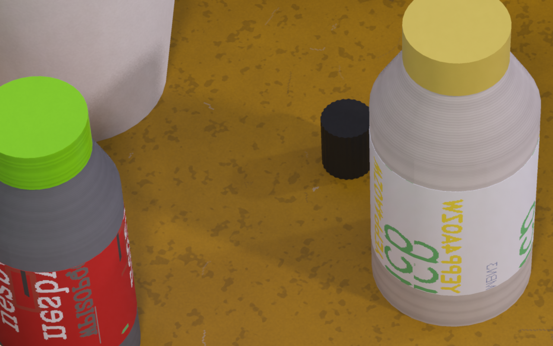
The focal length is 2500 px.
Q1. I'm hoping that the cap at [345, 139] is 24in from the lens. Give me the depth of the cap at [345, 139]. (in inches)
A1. 30.6

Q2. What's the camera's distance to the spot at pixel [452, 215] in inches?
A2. 28

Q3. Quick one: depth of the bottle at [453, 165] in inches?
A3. 27.4

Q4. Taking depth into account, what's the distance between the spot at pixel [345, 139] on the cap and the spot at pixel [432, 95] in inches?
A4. 3.5

